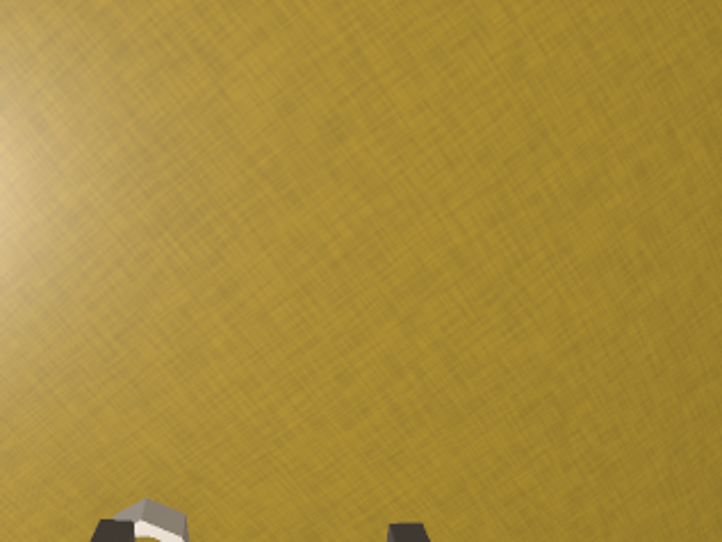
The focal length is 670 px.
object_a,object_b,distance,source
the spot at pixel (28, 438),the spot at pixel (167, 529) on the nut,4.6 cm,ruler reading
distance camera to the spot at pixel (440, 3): 15.2 cm
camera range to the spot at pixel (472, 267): 17 cm
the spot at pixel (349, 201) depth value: 16.1 cm
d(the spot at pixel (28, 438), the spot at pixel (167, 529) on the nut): 4.6 cm
